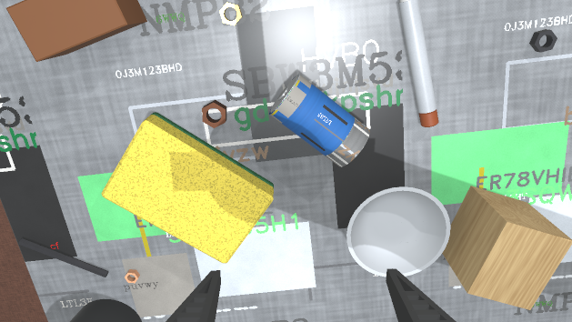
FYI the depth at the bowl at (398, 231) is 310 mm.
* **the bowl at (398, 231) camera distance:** 310 mm.
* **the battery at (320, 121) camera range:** 253 mm.
